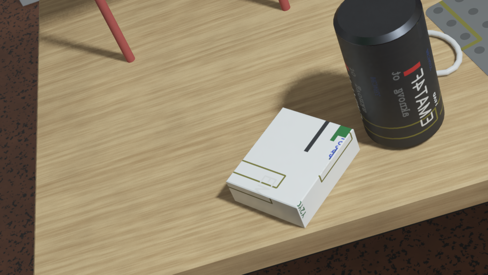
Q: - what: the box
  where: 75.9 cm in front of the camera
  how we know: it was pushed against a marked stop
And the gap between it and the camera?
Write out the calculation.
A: Distance ≈ 75.9 cm (as stated)
There's nothing to calculate: the depth is 75.9 cm.
